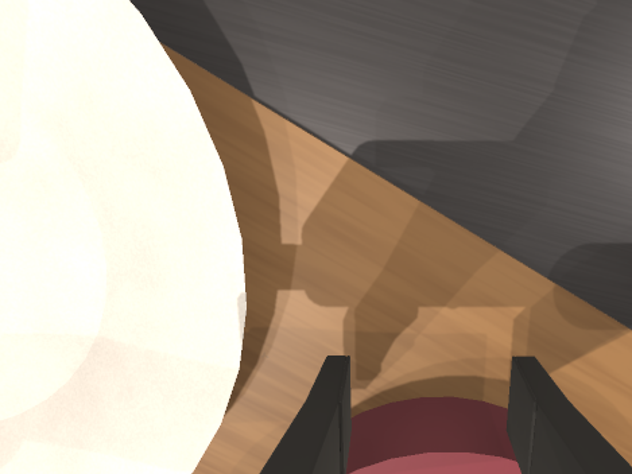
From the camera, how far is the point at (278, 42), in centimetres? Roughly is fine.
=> Approximately 12 centimetres.
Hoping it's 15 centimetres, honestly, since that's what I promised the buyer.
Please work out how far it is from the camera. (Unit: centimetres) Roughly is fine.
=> I'd estimate 12 centimetres.
